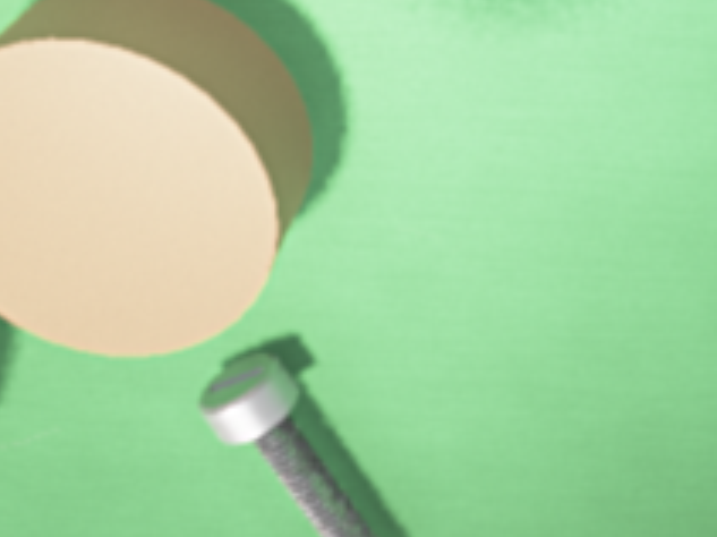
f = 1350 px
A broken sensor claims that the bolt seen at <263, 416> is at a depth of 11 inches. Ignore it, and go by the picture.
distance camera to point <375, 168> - 8.6 inches
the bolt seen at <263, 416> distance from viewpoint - 9.1 inches
